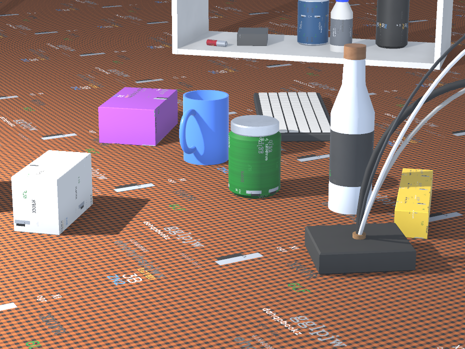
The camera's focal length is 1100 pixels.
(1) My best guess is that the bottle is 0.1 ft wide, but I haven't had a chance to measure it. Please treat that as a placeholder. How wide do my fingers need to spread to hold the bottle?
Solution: 0.2 ft
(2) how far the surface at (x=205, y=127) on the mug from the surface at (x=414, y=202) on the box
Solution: 1.3 ft
